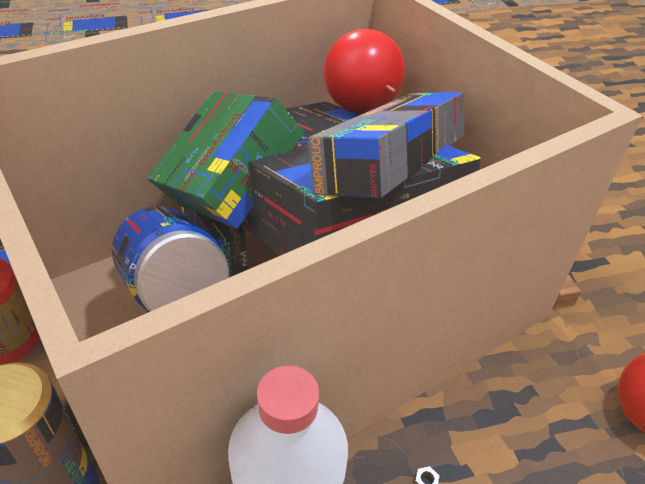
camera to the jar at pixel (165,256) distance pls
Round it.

Relative to the camera, the jar at pixel (165,256) sits at a depth of 42 cm.

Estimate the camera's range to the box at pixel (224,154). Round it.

The z-distance from the camera to the box at pixel (224,154) is 45 cm.

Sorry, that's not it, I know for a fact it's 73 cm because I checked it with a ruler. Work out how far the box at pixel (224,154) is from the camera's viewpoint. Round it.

The range from the camera to the box at pixel (224,154) is 73 cm.

